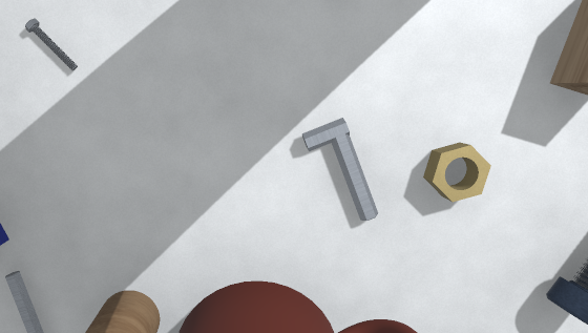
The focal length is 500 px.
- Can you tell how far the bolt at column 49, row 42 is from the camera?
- 23.9cm
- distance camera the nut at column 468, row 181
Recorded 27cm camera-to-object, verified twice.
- 27cm
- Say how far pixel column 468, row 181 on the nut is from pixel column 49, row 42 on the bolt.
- 22.4cm
